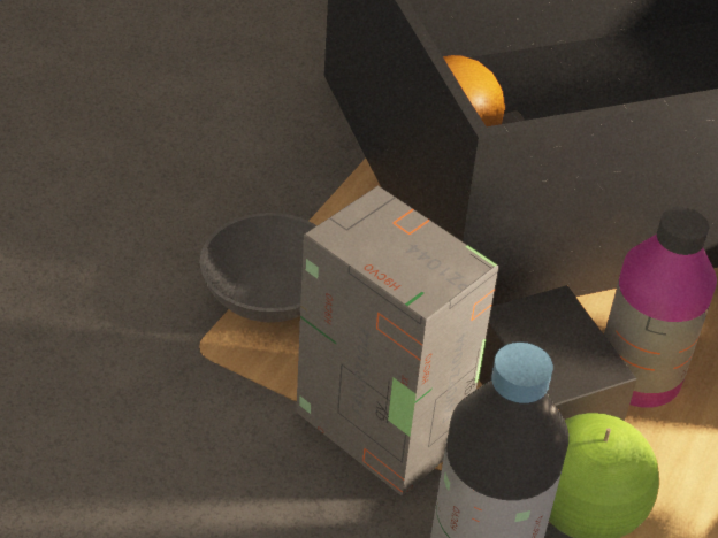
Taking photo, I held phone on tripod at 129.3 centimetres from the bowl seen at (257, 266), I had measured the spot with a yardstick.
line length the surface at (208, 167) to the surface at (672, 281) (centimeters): 52
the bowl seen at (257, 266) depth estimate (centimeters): 129.3
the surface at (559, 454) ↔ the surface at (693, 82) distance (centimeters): 73.6
